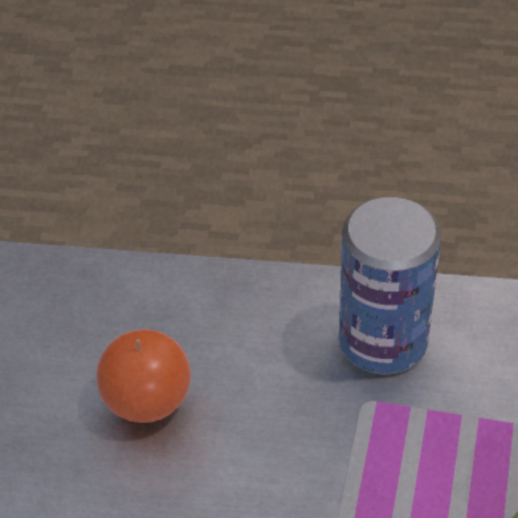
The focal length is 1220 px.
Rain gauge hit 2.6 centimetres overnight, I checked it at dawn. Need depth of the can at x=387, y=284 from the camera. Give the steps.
Physical size ~ 6.2 cm
Edge pixels: (341, 283), (434, 287)
Apparent size = sqrt((434 - 341)**2 + (287 - 283)**2) = 93 px
Distance = focal length * physical size / apparent size = 1220 * 6.2 / 93 = 81.3 cm
